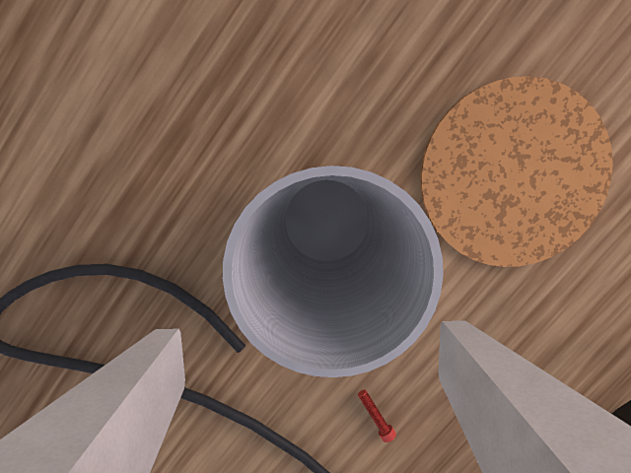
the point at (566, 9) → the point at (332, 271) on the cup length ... 0.175 metres
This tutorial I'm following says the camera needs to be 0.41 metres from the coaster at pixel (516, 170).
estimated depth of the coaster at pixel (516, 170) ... 0.243 metres
